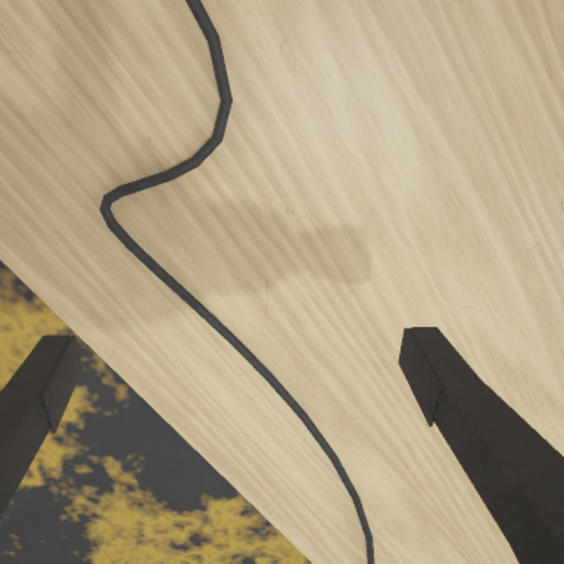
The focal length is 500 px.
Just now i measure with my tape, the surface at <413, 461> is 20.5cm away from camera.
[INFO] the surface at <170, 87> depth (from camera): 13.5cm
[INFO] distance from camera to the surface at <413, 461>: 20.5cm
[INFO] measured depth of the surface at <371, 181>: 15.2cm
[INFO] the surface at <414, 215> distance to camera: 15.7cm
